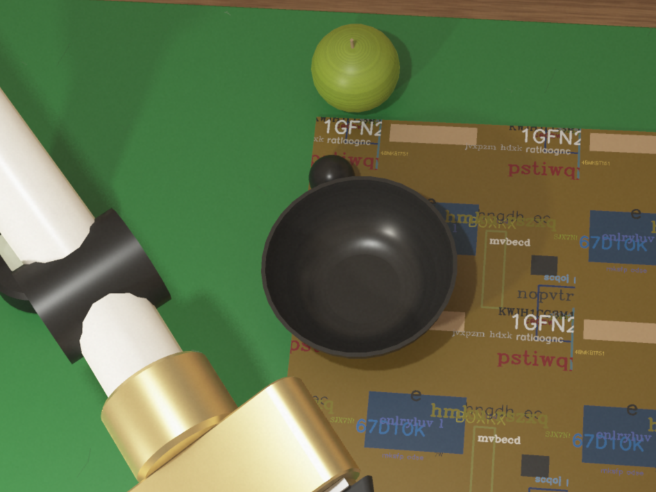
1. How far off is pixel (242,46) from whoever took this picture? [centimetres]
127.1
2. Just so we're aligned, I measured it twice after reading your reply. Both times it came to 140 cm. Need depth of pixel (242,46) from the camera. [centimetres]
140
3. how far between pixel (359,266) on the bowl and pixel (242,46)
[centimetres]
24.4
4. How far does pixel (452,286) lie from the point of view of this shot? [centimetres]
122.7
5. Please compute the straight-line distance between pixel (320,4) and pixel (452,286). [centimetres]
110
